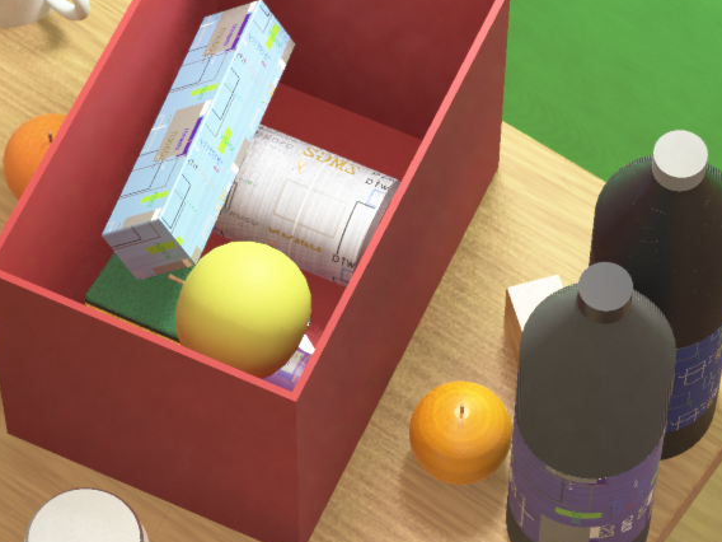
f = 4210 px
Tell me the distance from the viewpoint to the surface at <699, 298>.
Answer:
241 cm
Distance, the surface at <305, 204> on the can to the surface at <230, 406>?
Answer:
22 cm
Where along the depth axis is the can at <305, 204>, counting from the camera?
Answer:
259 cm
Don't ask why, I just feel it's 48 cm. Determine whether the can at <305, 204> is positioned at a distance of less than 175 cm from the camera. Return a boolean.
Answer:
false
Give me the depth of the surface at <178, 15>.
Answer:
259 cm
